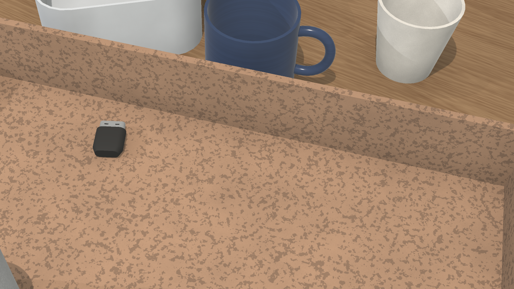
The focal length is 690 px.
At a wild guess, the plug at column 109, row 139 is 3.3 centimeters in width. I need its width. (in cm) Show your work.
Depth ~ 61.9 cm
Edge pixels: (95, 136), (124, 141)
Apparent size = sqrt((124 - 95)**2 + (141 - 136)**2) = 29 px
True size = depth * apparent size / focal length = 61.9 * 29 / 690 = 2.6 cm
